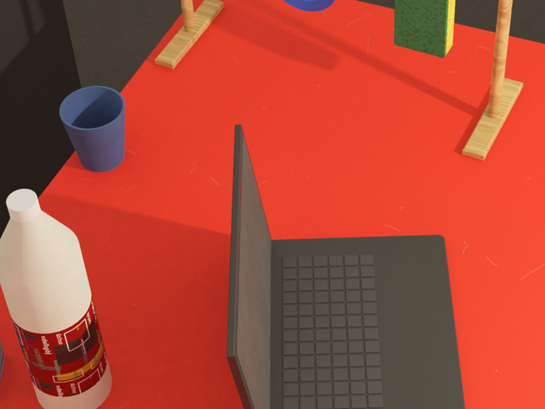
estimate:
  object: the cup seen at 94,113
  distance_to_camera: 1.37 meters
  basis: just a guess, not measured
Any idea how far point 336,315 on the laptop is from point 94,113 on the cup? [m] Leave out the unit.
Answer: 0.46
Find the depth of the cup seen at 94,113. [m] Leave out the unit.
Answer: 1.7
